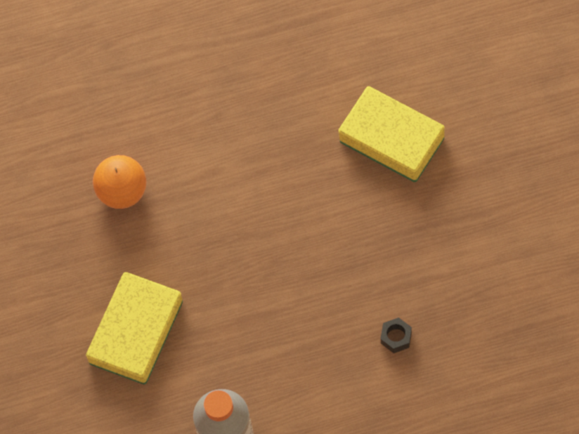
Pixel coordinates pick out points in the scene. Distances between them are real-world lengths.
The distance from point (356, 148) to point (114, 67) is 0.3 m.
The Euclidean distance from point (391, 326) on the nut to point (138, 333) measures 0.28 m.
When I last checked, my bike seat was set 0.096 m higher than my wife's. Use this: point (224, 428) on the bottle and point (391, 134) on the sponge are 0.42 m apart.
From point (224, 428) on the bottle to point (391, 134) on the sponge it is 0.42 m.
